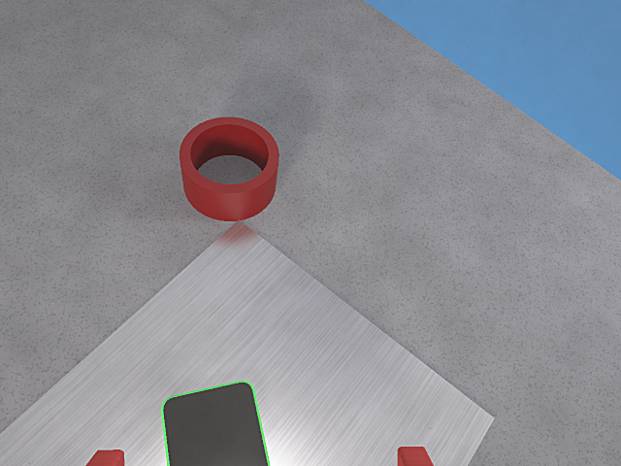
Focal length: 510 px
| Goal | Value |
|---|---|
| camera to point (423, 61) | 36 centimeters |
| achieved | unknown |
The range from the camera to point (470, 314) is 49.4 centimeters.
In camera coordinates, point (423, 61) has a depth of 68.2 centimeters.
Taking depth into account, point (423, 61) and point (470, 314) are 35.8 centimeters apart.
